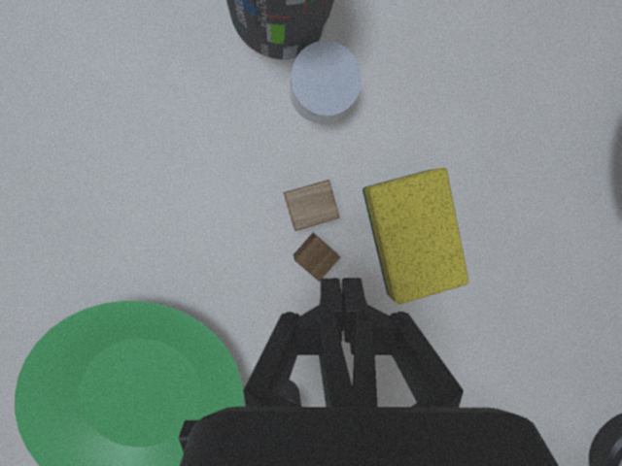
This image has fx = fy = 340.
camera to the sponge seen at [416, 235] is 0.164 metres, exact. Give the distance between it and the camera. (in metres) 0.164 metres
